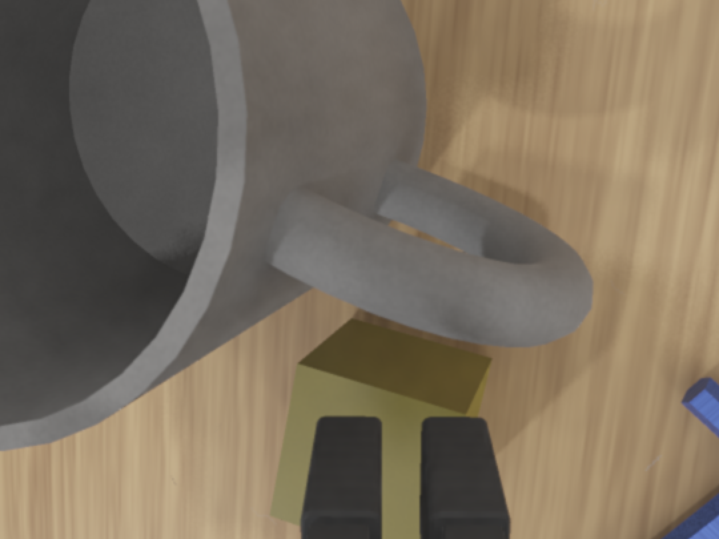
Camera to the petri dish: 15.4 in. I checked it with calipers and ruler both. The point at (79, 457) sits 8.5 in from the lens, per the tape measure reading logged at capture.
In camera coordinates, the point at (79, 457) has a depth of 8.5 in.
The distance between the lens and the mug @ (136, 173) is 7.4 in.
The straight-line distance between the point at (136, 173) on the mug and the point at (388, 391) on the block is 3.3 in.
